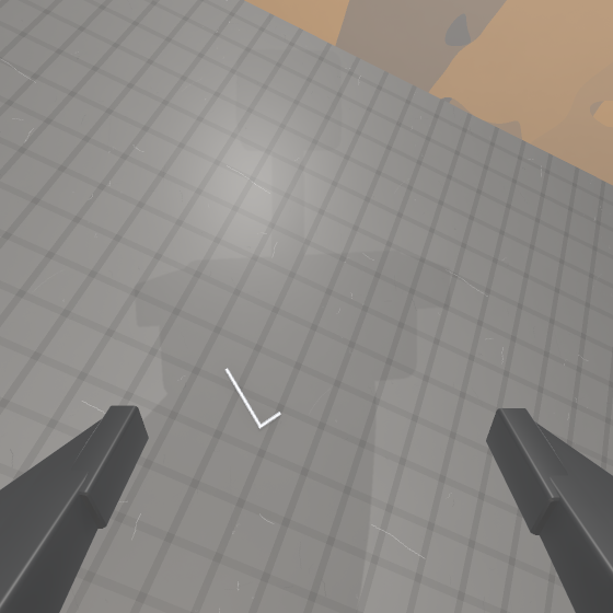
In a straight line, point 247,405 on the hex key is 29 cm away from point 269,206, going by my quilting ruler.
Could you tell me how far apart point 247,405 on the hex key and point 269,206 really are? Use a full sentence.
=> Measured in 3D, the distance from point 247,405 on the hex key to point 269,206 is 29 cm.
